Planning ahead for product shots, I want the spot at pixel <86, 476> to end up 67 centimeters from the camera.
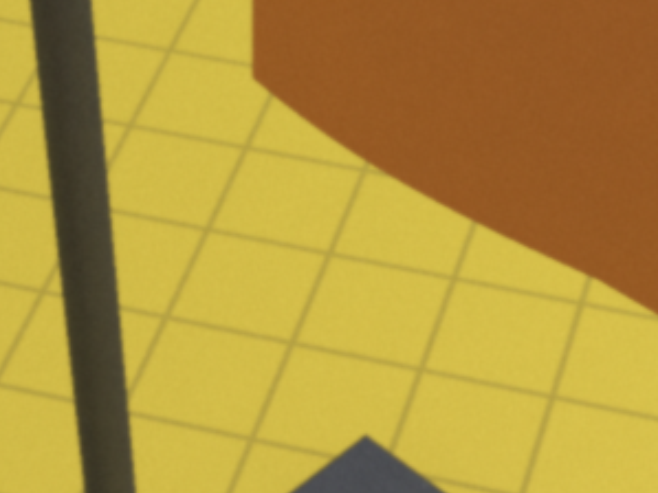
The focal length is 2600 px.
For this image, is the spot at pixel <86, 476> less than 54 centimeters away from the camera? Yes
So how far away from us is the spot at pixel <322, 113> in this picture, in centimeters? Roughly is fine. 32
